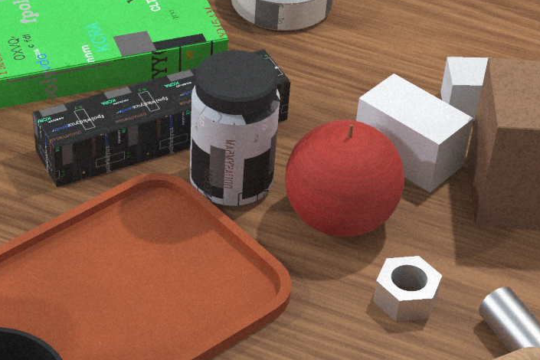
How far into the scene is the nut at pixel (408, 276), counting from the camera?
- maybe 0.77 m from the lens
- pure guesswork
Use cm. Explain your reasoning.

True span: about 4.0 cm
Edge pixels: (378, 276), (435, 300)
Apparent span = sqrt((435 - 378)^2 + (300 - 276)^2) = 62 px
Focal length: about 1360 px
Distance = focal length * true span / apparent span = 1360 * 4.0 / 62 = 87.7 cm
